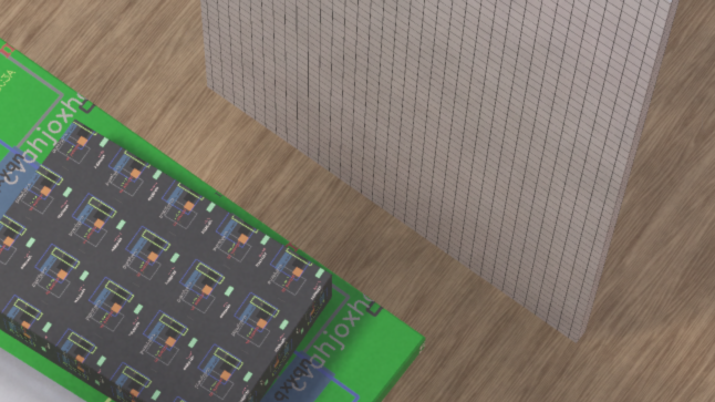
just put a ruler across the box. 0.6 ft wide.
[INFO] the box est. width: 0.6 ft.
